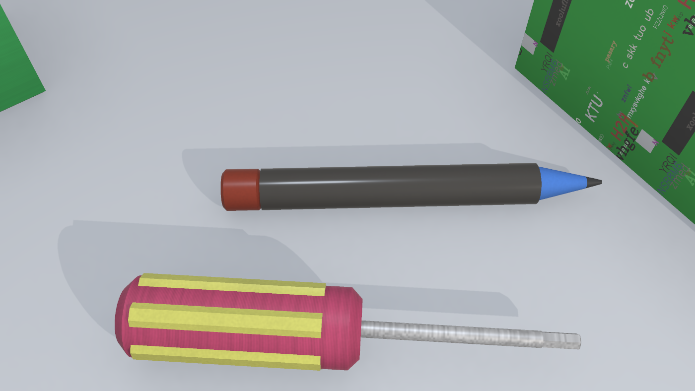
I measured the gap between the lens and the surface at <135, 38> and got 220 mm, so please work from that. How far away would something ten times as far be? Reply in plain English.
That comes to 2200 mm.
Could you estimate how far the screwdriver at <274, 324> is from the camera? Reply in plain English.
The depth is 140 mm.
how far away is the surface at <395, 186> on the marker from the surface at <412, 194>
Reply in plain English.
I get 5 mm.
